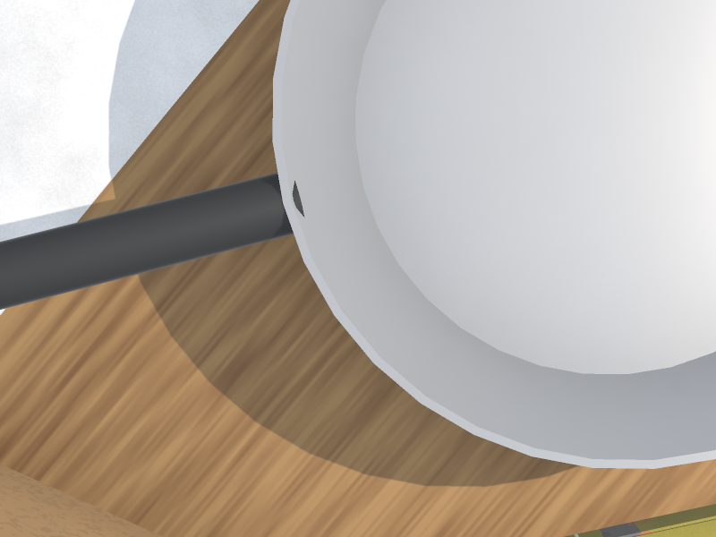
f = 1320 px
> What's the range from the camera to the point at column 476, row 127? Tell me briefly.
Its depth is about 48.4 cm.
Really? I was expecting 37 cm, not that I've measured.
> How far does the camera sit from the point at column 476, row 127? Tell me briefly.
Estimated at 48.4 cm.
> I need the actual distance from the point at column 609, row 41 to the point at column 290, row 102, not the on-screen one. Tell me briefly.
About 12.2 cm apart.
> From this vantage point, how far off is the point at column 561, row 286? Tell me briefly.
48.5 cm.
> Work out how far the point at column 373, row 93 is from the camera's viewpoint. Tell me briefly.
The depth is 48.4 cm.
